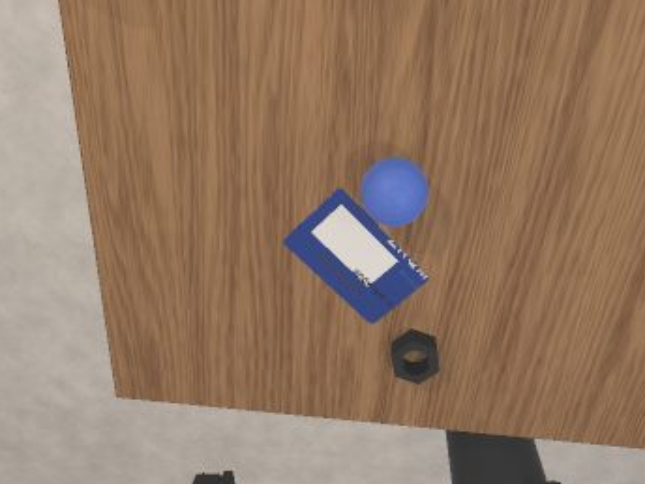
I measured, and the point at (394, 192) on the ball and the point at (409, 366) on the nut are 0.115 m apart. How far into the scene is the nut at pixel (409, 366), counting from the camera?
0.328 m
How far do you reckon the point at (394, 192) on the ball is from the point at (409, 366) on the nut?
0.115 m
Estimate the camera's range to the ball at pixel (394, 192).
0.264 m
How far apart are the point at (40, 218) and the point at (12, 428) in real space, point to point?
0.491 m
